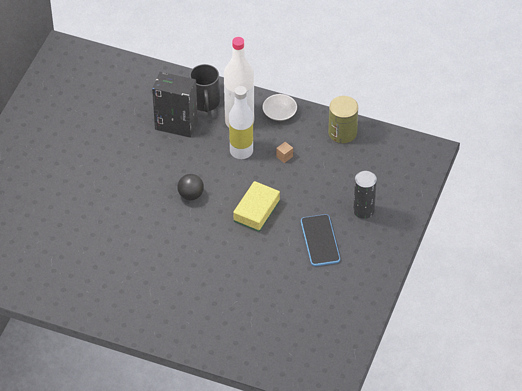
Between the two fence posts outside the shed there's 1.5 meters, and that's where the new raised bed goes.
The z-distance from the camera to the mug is 5.1 meters.
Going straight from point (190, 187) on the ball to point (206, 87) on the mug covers 0.3 meters.
